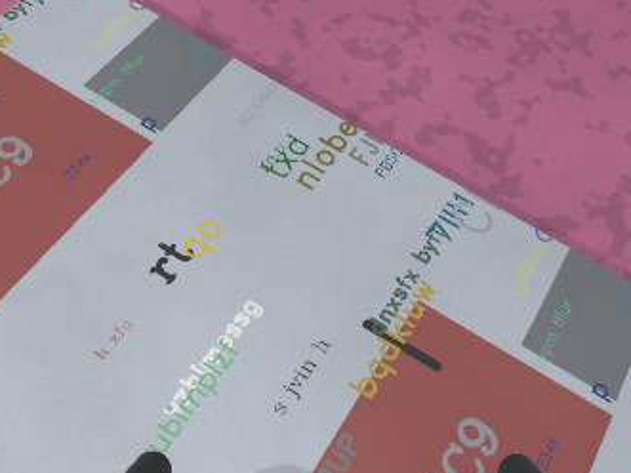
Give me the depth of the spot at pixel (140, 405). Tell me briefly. The spot at pixel (140, 405) sits 0.156m from the camera.
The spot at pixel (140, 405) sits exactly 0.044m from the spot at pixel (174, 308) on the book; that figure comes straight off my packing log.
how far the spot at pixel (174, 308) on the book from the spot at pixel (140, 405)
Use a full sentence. The distance from the spot at pixel (174, 308) on the book to the spot at pixel (140, 405) is 0.044m.
